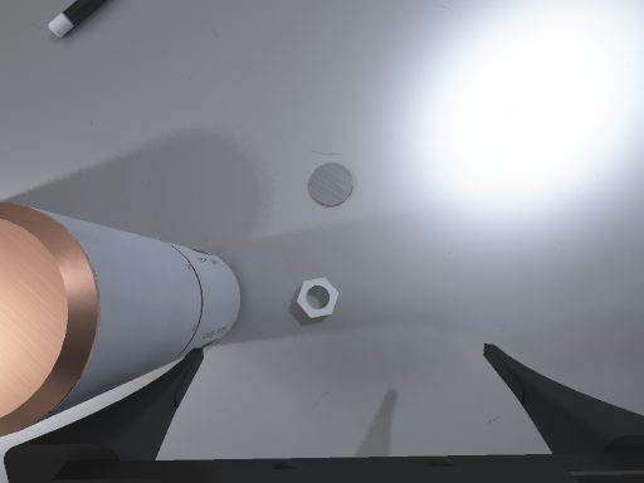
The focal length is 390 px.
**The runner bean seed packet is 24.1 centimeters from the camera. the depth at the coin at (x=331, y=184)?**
~21.9 centimeters.

